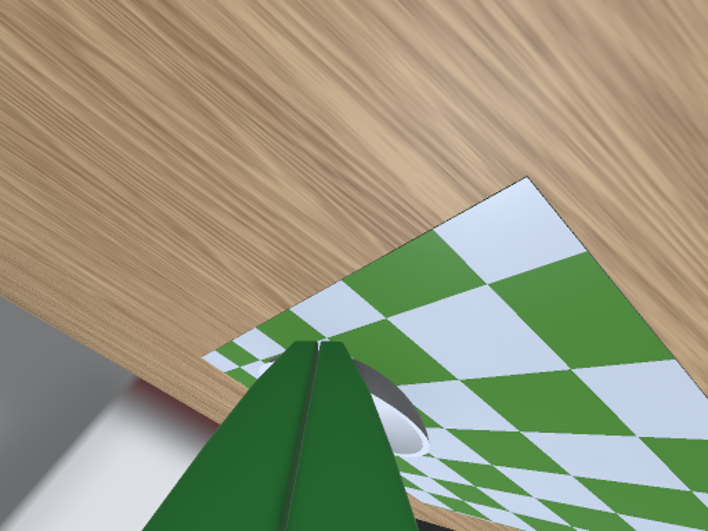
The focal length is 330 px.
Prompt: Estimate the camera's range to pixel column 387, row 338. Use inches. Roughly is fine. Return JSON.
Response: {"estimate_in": 5}

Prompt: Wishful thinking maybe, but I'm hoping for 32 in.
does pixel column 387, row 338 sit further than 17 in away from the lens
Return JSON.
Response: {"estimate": false}

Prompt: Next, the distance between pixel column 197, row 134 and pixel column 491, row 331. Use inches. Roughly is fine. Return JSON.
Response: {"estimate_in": 4}

